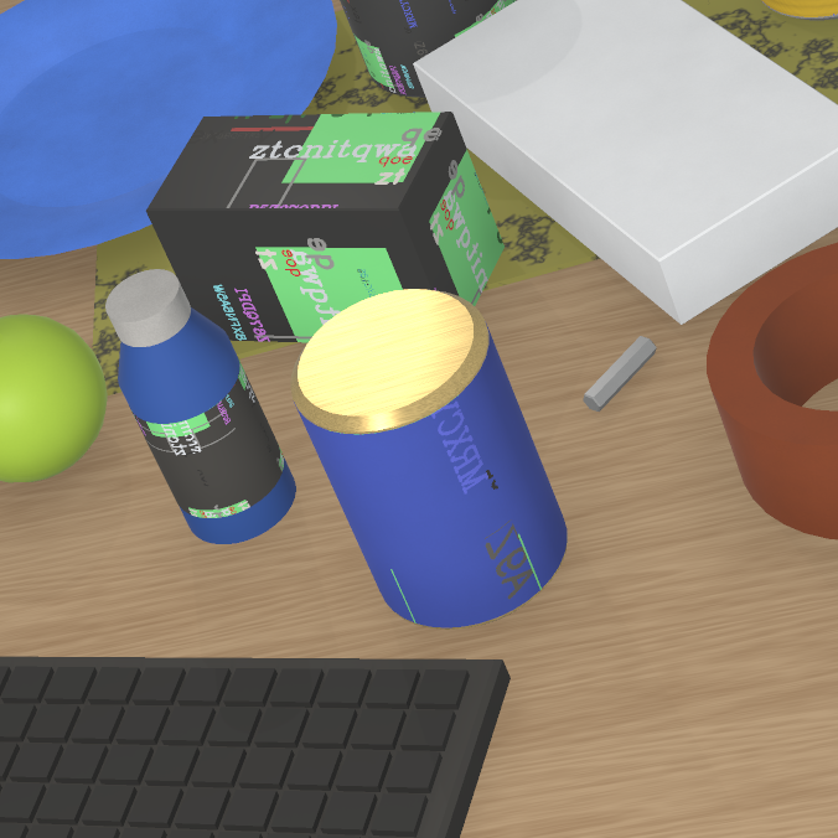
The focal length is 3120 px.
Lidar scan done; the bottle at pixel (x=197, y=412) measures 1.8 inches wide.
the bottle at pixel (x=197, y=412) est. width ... 1.8 inches.
